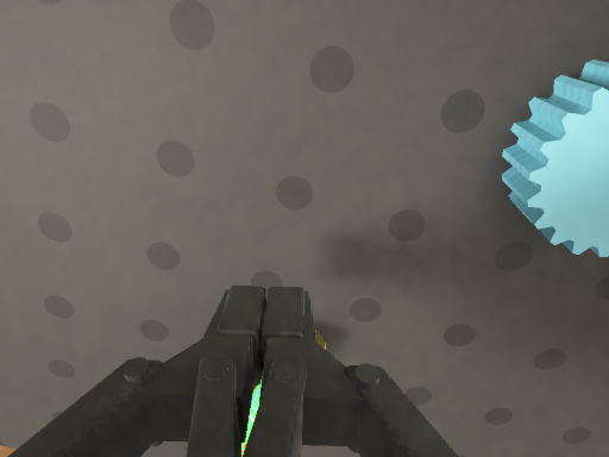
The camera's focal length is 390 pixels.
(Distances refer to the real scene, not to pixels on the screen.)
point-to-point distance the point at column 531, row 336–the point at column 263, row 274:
3.8 in.
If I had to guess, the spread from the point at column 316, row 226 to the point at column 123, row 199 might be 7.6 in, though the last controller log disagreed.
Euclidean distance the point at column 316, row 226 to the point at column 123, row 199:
2.4 in.
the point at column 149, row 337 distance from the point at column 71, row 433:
3.5 in.
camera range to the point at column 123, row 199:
4.7 in.
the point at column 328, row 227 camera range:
4.7 in.
